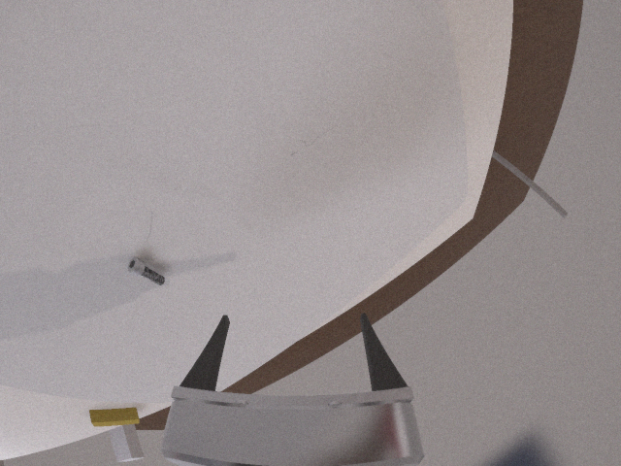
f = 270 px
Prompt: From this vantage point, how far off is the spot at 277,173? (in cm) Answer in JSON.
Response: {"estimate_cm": 13.9}

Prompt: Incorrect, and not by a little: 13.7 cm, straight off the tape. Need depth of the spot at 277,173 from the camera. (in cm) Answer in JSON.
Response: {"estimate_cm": 13.7}

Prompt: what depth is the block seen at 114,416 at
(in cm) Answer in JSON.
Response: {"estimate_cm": 24.6}

